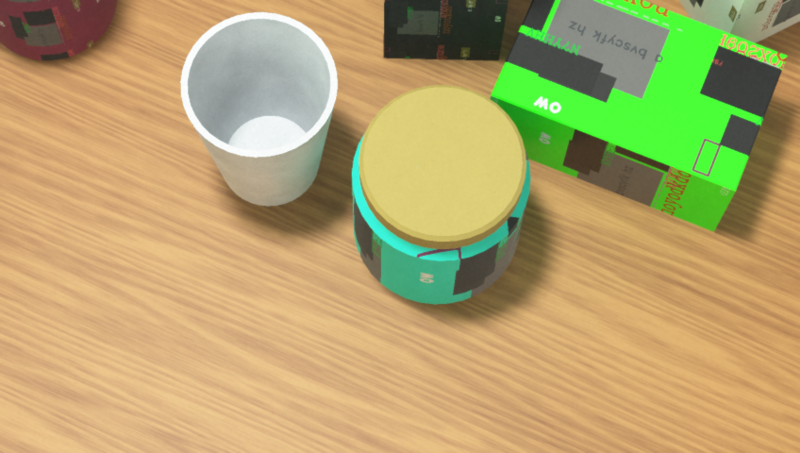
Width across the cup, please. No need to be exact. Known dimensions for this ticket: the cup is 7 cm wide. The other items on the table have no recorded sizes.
7 cm wide.

